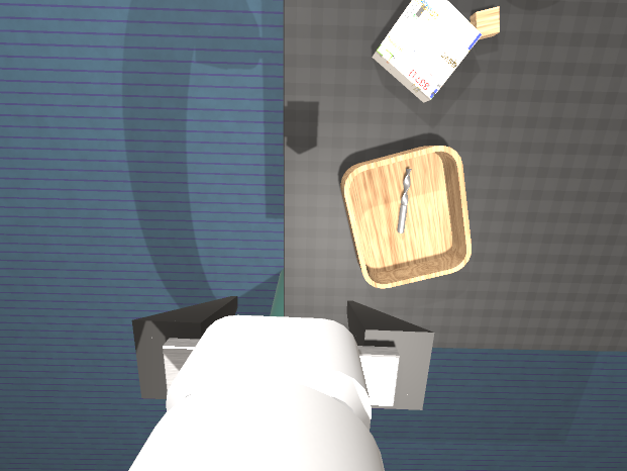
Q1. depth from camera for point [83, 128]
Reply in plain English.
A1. Somewhere near 105.5 cm.

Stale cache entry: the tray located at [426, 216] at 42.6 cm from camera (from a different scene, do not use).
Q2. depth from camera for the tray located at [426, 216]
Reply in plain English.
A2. I'd estimate 39.2 cm.

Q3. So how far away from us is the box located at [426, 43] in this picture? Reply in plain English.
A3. About 31.2 cm.

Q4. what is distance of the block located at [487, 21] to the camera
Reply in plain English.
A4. Its depth is about 31.7 cm.

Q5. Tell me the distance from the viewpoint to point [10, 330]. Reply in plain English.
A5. Close to 130.4 cm.

